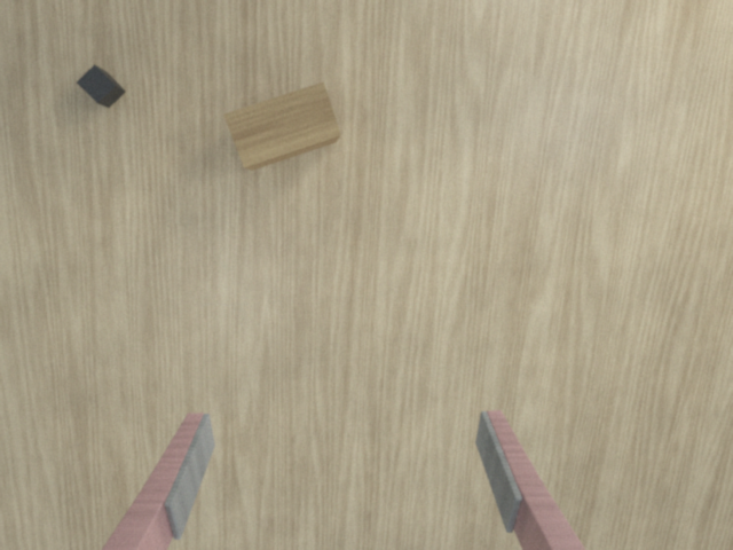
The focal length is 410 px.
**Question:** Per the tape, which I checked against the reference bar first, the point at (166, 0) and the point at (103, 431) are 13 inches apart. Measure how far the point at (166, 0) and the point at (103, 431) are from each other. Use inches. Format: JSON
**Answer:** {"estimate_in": 13}

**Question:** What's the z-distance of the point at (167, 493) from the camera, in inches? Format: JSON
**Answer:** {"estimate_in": 2.8}

